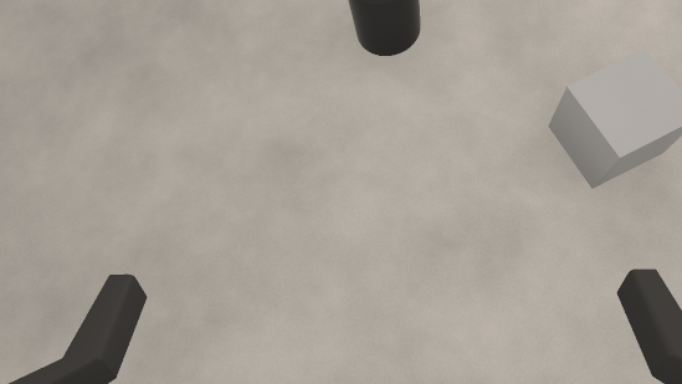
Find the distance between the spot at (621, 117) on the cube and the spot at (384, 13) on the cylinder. 0.122 m.
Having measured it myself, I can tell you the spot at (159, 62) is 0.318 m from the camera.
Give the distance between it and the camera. 0.318 m.
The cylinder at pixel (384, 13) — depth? 0.253 m.
